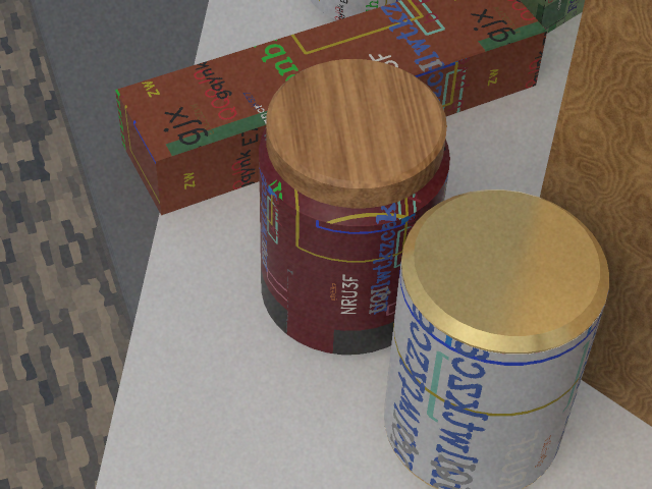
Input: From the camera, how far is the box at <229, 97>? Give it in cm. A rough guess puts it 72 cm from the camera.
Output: 61.7
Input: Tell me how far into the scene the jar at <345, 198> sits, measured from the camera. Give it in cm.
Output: 49.3
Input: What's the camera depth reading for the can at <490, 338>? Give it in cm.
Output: 44.8
